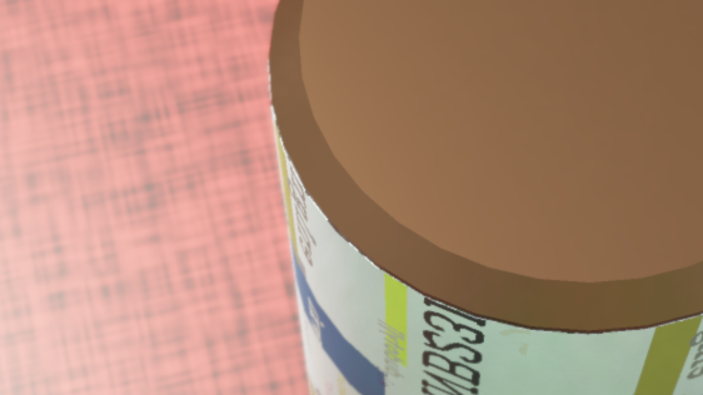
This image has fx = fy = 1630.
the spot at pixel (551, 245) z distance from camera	181 millimeters
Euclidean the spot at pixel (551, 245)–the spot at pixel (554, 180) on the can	8 millimeters
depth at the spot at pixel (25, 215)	311 millimeters
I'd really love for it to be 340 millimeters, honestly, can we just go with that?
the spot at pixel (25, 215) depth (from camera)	311 millimeters
